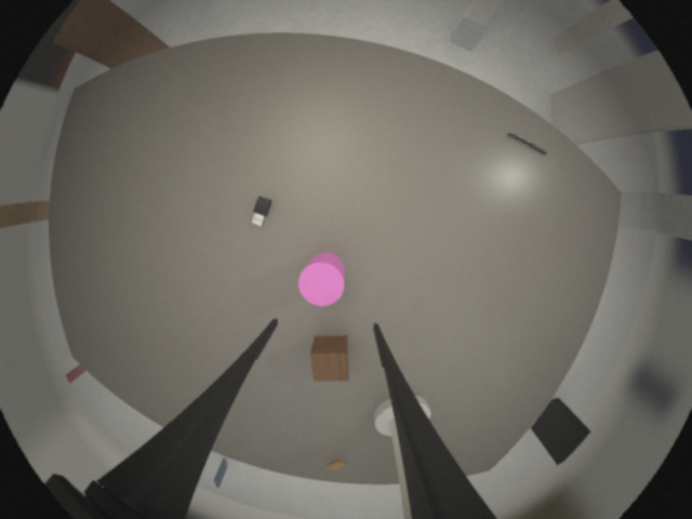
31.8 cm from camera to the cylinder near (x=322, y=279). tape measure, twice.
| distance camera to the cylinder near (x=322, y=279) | 31.8 cm |
